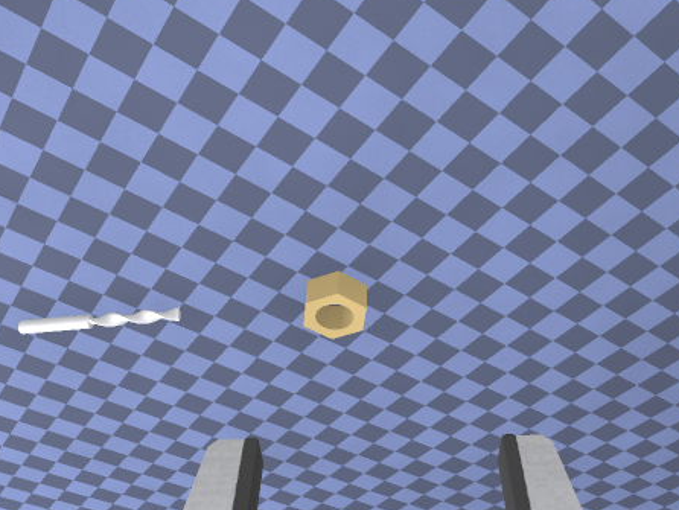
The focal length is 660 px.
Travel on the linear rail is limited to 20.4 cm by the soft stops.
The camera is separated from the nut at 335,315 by 22.1 cm.
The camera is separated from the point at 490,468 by 29.7 cm.
